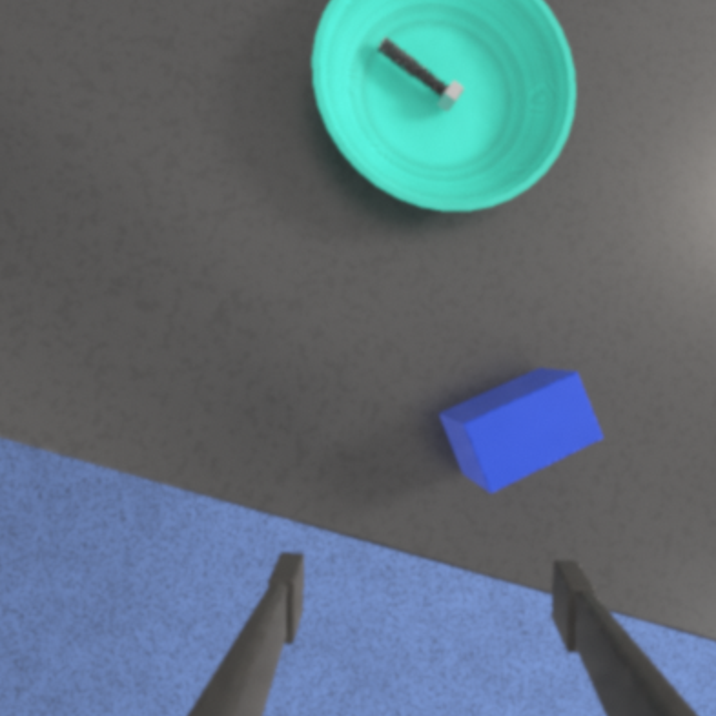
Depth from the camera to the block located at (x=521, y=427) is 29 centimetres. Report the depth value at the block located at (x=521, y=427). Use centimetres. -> 29 centimetres
